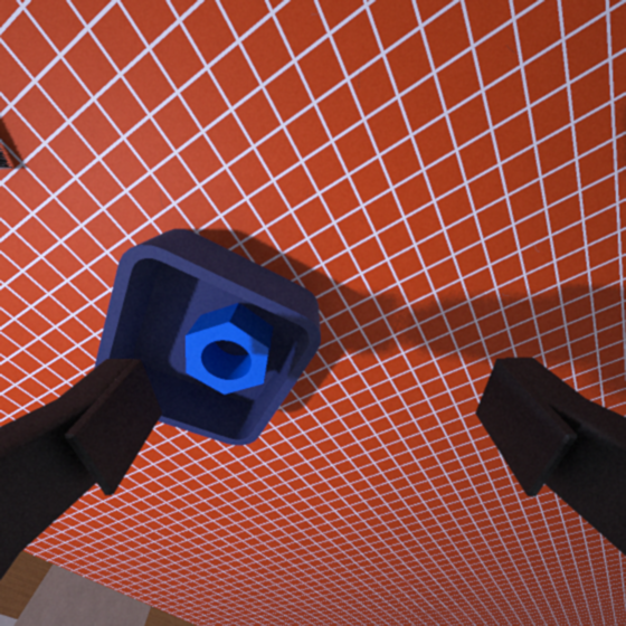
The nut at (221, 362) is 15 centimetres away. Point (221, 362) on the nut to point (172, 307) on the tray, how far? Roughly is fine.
~4 centimetres

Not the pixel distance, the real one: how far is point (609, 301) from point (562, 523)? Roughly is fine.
~24 centimetres

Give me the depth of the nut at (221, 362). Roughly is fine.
15 centimetres

